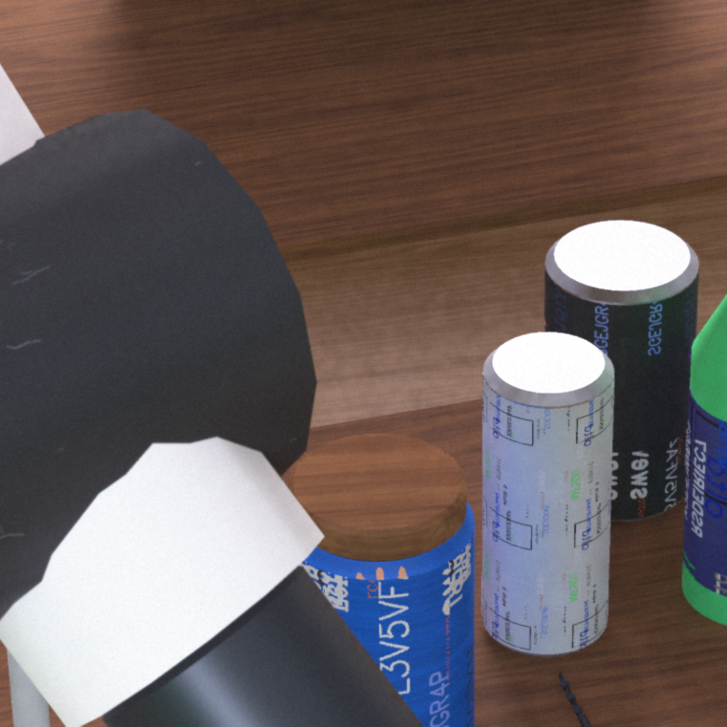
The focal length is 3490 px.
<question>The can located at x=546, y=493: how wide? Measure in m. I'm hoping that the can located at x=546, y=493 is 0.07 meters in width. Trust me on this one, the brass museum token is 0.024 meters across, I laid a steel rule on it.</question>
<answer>0.05 meters.</answer>
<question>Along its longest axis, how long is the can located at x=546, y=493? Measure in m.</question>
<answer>0.14 meters.</answer>
